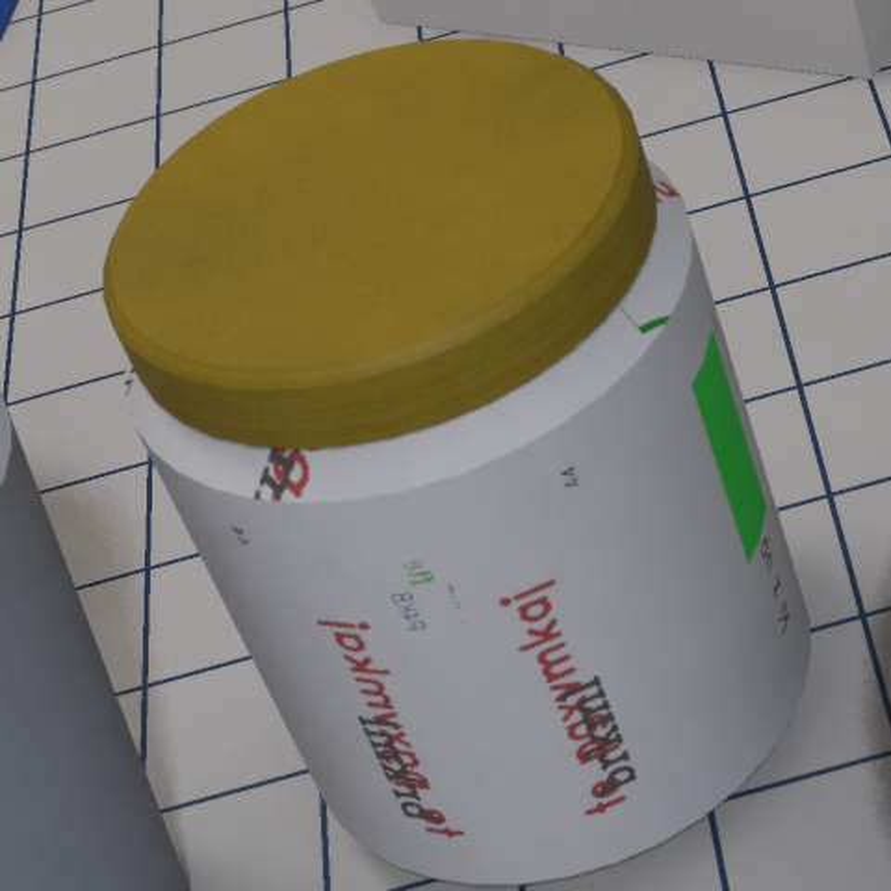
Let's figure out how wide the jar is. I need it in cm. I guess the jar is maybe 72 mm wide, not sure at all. 8.6 cm
